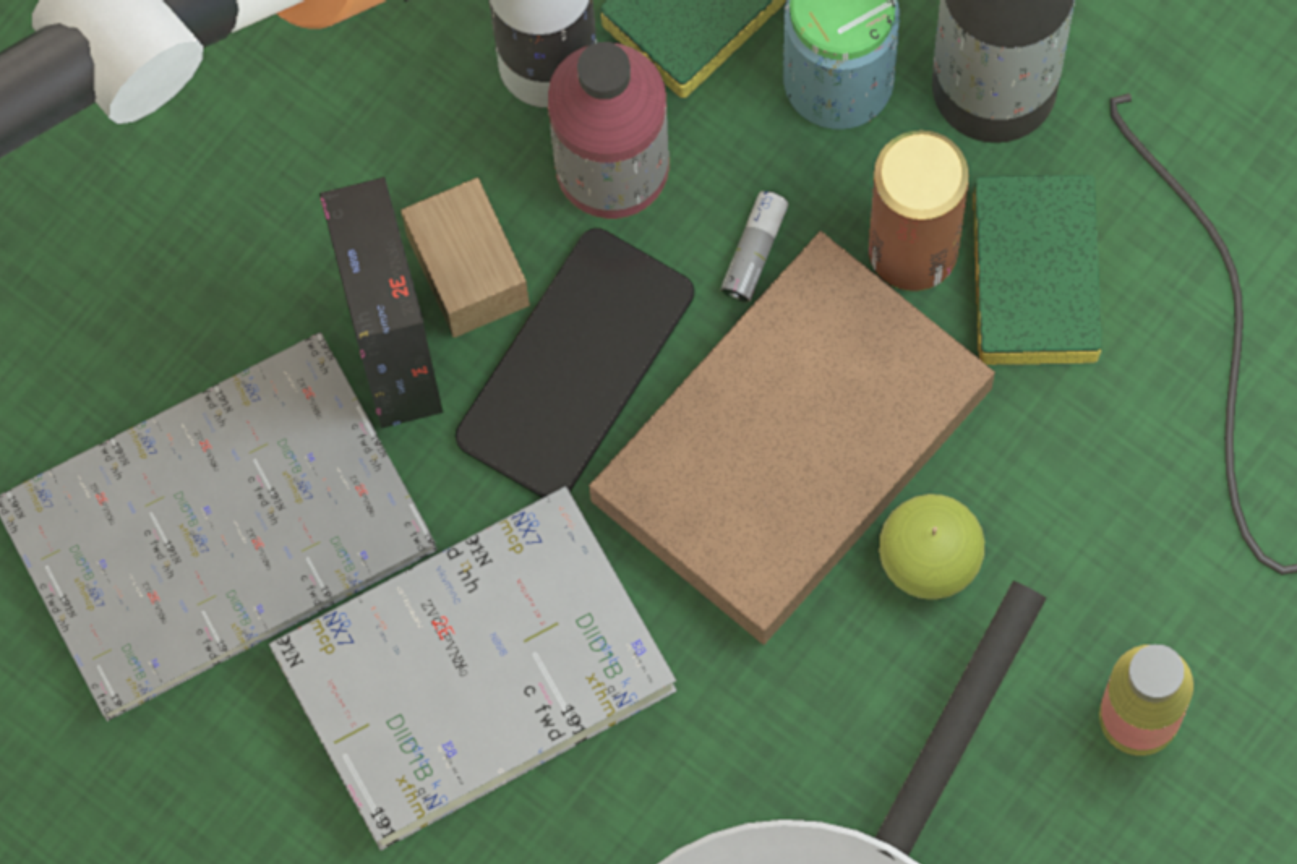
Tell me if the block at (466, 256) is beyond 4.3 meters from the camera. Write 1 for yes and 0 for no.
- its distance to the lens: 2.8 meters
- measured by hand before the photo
0
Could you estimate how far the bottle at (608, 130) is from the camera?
2.7 meters
